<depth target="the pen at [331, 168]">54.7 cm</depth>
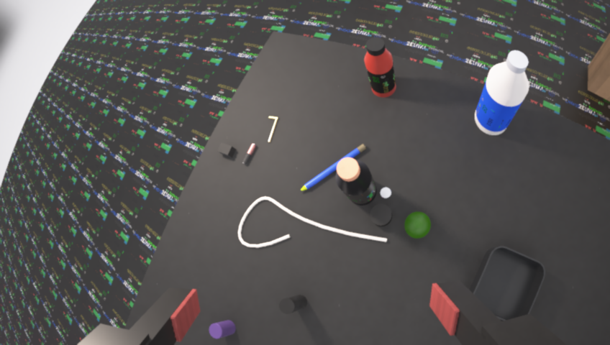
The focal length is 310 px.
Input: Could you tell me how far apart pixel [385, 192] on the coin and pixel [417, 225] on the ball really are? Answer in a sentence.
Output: It comes to 9 cm.
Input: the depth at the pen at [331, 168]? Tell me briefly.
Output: From what you told me, 54.7 cm.
